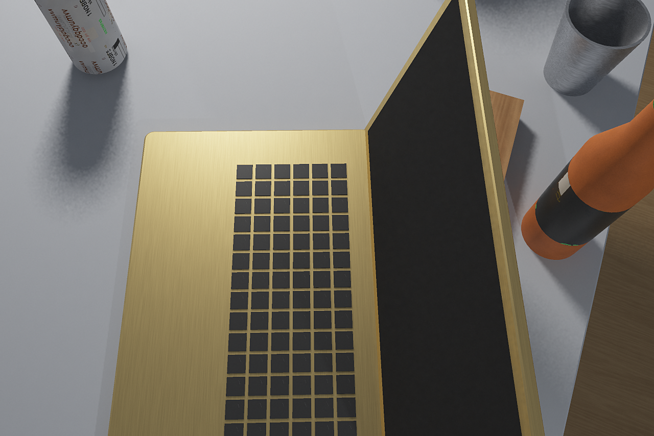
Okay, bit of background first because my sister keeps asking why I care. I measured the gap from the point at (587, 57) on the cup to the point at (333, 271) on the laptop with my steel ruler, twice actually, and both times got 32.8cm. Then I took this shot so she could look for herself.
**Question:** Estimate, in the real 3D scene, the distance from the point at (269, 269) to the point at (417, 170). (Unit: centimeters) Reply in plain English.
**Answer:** As the crow flies, the point at (269, 269) to the point at (417, 170) is 17.3cm.

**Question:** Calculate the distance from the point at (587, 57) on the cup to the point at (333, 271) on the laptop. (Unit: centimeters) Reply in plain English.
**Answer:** The segment joining the point at (587, 57) on the cup and the point at (333, 271) on the laptop has a length of 32.8cm.

